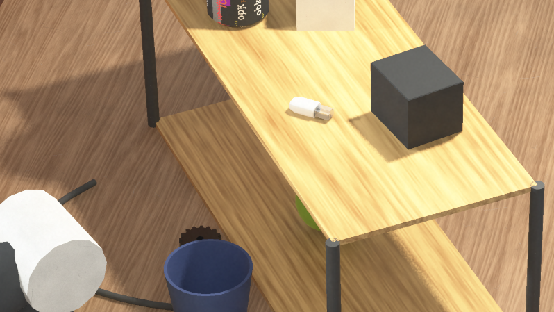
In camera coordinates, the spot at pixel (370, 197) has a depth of 2.4 meters.
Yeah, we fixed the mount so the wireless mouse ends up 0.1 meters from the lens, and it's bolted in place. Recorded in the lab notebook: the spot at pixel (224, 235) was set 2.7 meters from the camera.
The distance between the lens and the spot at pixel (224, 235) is 2.7 meters.
